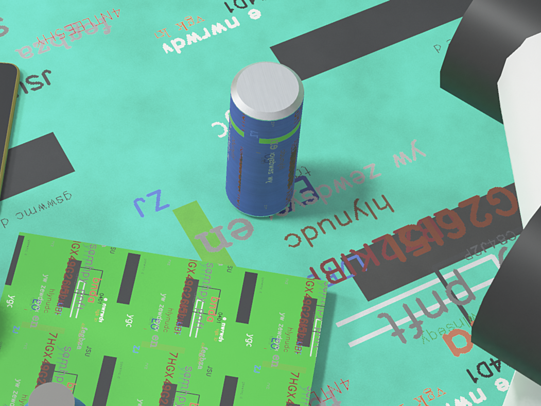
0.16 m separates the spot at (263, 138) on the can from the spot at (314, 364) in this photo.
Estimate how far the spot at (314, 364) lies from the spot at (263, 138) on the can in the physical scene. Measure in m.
0.16 m

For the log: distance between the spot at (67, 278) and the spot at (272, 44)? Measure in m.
around 0.27 m

